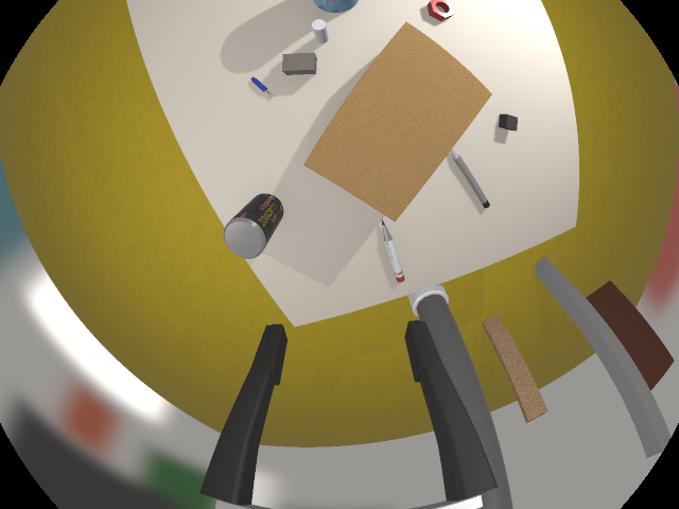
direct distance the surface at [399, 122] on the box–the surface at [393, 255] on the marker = 25.3 centimeters
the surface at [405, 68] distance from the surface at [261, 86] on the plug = 22.4 centimeters
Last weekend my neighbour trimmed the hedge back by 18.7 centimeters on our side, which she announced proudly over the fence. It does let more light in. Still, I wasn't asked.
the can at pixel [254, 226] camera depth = 30.2 centimeters
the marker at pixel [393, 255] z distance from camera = 44.2 centimeters
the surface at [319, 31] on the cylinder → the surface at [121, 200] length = 164 centimeters
